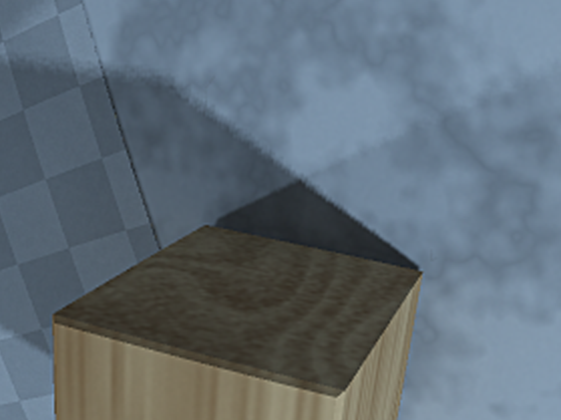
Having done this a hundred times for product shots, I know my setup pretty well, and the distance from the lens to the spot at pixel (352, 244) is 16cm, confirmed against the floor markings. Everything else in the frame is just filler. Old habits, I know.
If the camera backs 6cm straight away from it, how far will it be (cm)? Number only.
22
